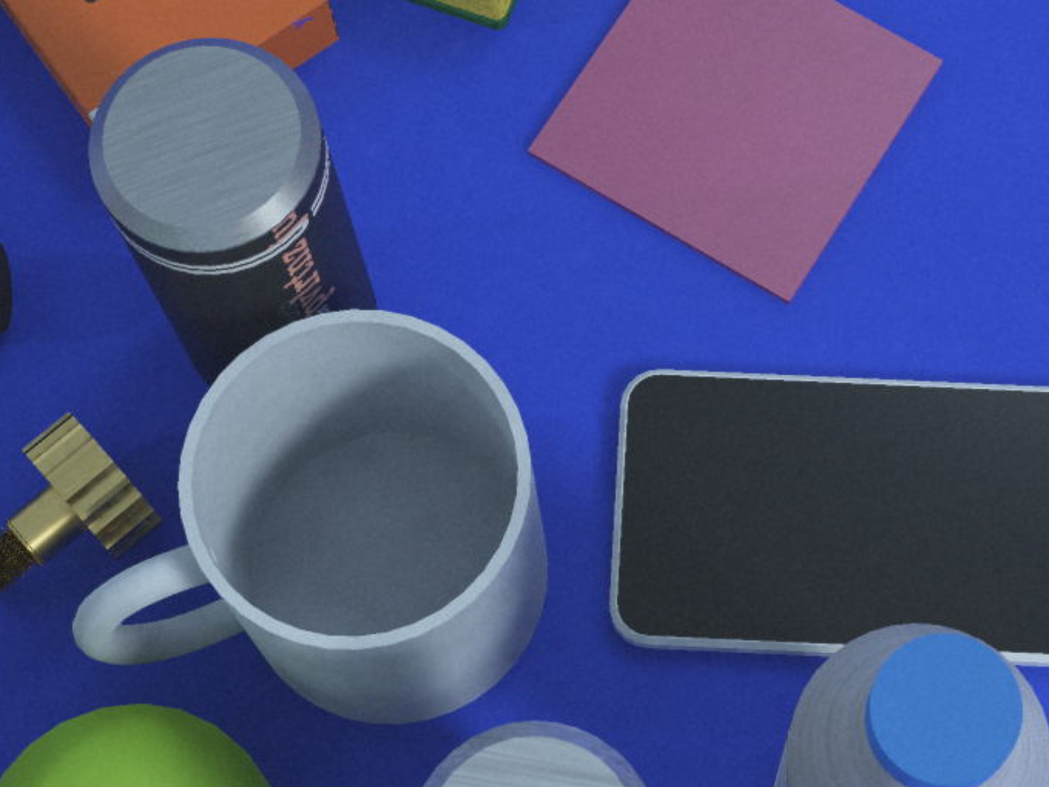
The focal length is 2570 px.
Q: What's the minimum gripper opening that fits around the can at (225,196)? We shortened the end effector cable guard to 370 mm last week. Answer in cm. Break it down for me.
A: Depth: about 58.3 cm
Opposite edges: (127, 244), (328, 151)
Size in the image = sqrt((328 - 127)^2 + (244 - 151)^2) = 221 px
True size = depth * size in the image / focal length = 58.3 * 221 / 2570 = 5.0 cm
